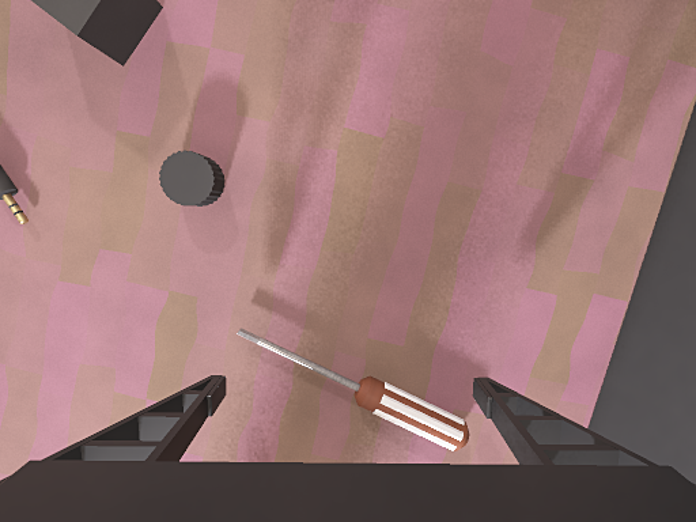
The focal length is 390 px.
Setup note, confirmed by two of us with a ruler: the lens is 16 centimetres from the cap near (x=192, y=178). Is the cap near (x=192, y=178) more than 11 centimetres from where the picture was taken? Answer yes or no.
Yes.

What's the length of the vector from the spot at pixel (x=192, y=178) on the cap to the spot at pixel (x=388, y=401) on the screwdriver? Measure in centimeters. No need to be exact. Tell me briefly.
It comes to 13 centimetres.

